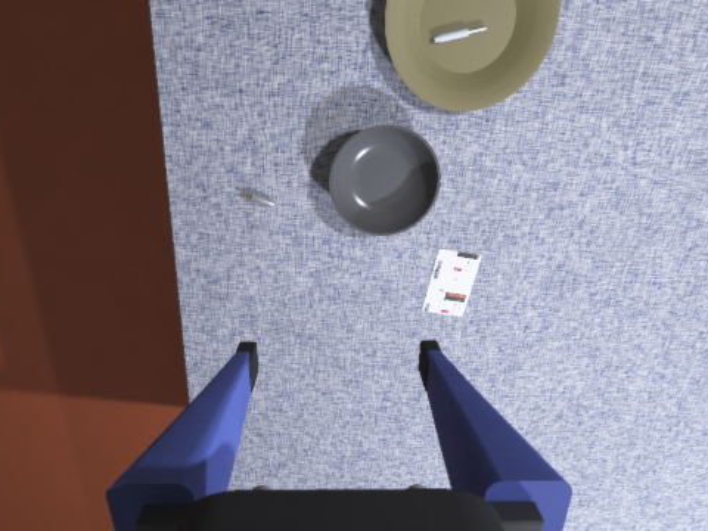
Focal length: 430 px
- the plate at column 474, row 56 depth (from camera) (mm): 434
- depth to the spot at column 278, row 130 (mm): 453
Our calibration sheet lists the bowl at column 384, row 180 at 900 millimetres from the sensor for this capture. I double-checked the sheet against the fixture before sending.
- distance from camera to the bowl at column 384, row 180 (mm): 900
